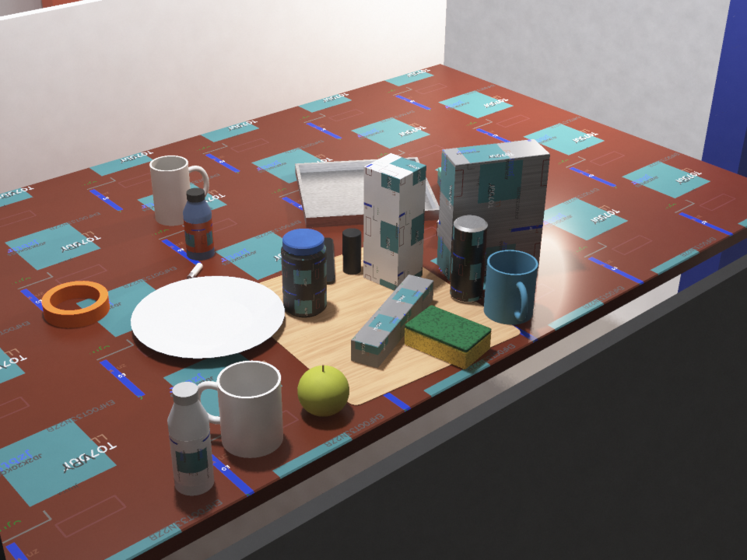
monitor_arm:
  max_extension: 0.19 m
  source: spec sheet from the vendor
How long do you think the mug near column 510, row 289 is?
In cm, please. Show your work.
Depth: about 164.8 cm
Edge pixels: (507, 323), (513, 251)
Apparent span = sqrt((513 - 507)^2 + (323 - 251)^2) = 72 px
Focal length: about 1060 px
True span = depth * apparent span / focal length = 164.8 * 72 / 1060 = 11.2 cm
